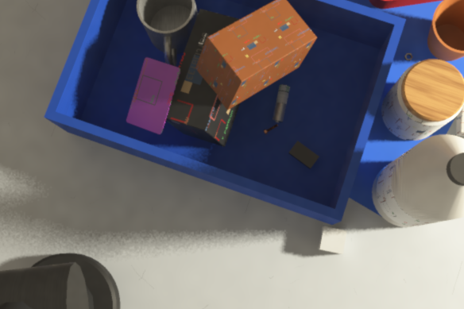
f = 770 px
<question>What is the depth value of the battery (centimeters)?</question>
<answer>About 104.2 cm.</answer>
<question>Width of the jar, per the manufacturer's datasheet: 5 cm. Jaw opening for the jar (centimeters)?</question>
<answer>5 cm.</answer>
